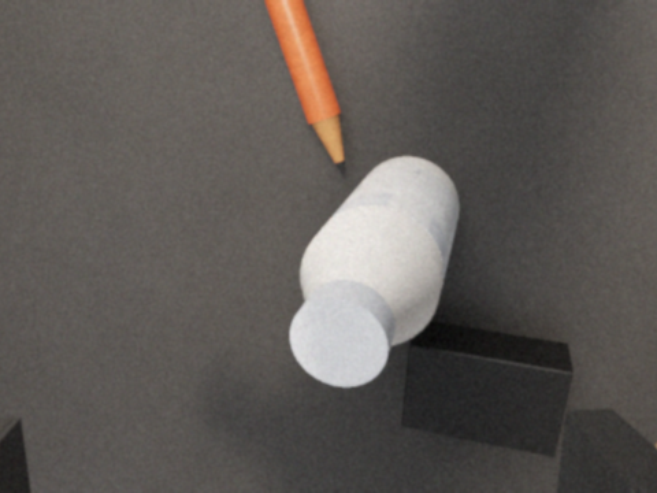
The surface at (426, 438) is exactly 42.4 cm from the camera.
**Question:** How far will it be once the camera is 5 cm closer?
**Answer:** 37.4 cm

